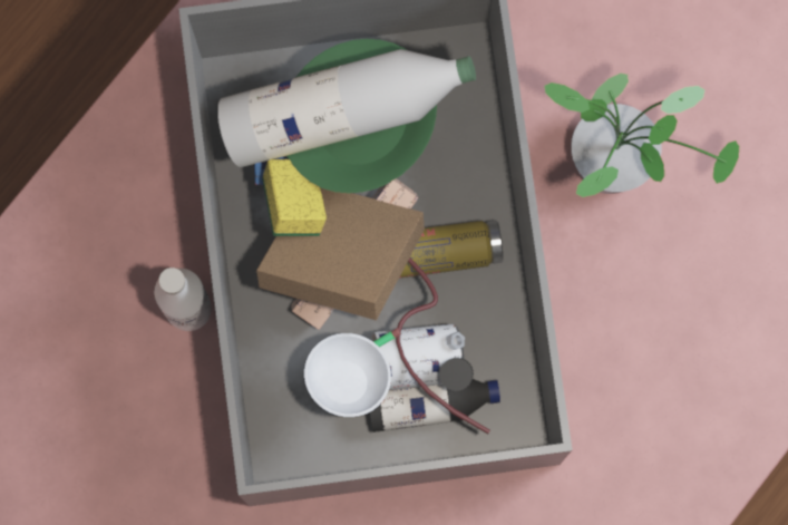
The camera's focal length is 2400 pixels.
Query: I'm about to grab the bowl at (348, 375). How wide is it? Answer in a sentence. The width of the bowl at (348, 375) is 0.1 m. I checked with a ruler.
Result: The span of the bowl at (348, 375) from edge to edge is 0.1 m.
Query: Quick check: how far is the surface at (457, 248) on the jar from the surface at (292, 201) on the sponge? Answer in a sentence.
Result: The surface at (457, 248) on the jar and the surface at (292, 201) on the sponge are 0.23 m apart.
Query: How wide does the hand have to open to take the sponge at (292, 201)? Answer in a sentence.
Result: Edge to edge, the sponge at (292, 201) spans 0.06 m.
